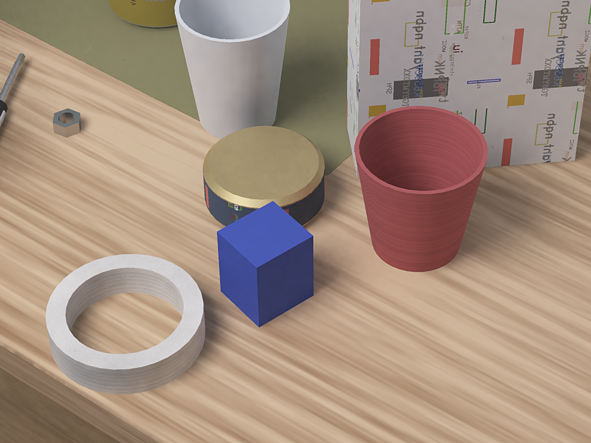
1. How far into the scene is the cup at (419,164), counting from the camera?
1.115 metres
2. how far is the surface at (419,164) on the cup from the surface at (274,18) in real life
0.161 metres
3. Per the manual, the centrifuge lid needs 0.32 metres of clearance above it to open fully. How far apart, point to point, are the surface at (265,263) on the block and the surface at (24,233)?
0.199 metres
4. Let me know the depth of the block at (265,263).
1.027 metres
